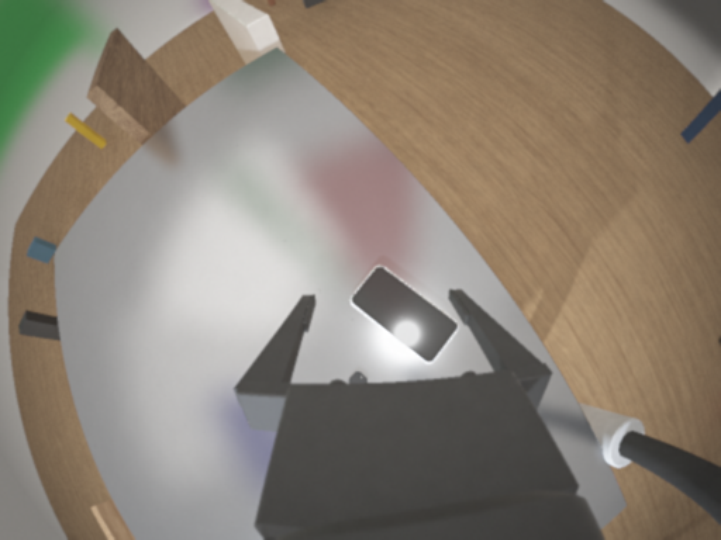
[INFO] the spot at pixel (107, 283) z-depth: 55.4cm
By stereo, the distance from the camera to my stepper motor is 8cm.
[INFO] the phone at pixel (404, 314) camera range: 41.9cm
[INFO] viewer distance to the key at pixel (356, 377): 41.1cm
